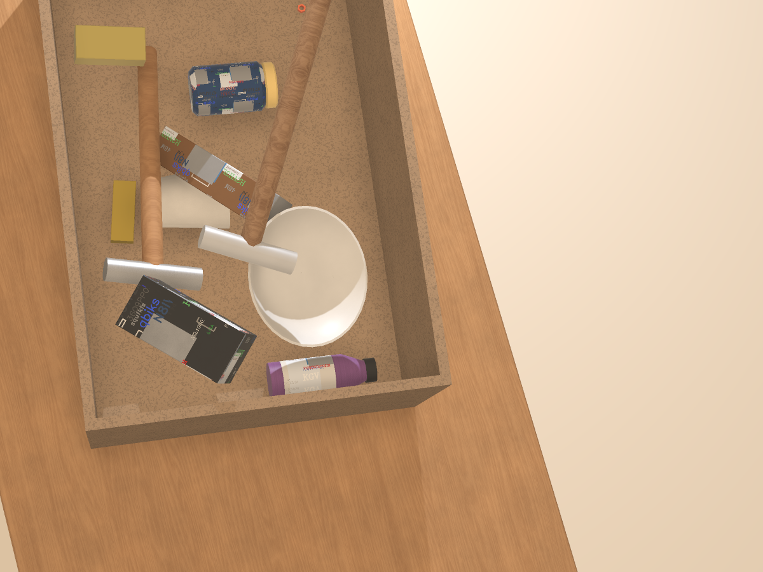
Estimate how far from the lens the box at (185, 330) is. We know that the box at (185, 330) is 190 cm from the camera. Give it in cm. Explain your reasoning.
Distance from the camera = 190.0 cm (your figure)
Answer: 190.0 cm
